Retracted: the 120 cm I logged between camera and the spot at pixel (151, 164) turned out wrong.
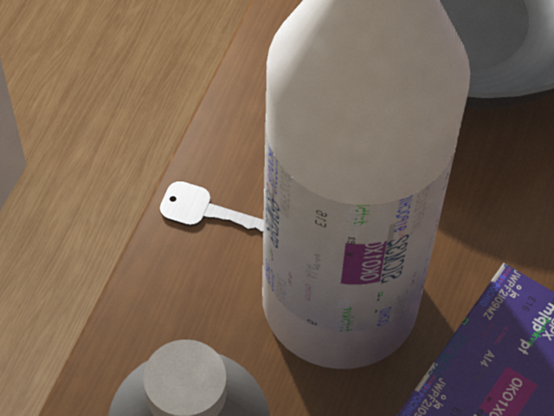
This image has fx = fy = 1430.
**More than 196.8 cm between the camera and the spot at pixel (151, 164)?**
no

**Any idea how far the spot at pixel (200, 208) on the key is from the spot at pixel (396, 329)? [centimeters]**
12.3 cm

